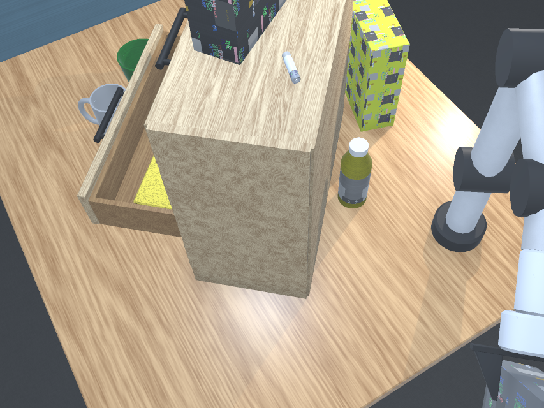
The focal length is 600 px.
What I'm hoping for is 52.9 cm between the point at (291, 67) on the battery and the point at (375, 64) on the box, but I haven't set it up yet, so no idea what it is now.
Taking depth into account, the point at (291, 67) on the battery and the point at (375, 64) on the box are 34.5 cm apart.
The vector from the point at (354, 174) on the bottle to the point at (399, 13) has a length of 198.2 cm.
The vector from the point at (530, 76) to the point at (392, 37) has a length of 36.8 cm.
